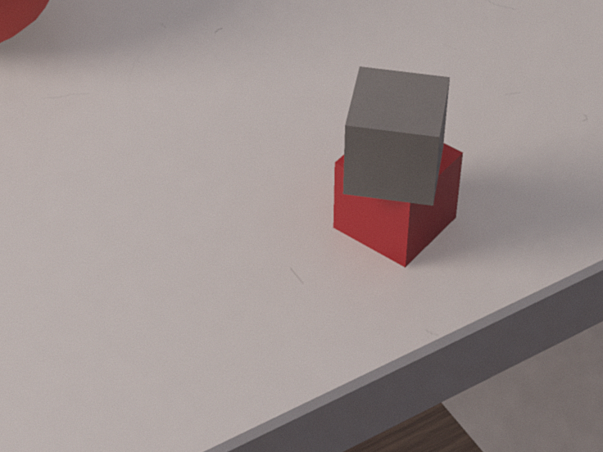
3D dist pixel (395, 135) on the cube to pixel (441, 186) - 1.4in
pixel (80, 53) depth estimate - 19.4in
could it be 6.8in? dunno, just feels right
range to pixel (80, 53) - 19.4in
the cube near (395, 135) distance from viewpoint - 15.2in
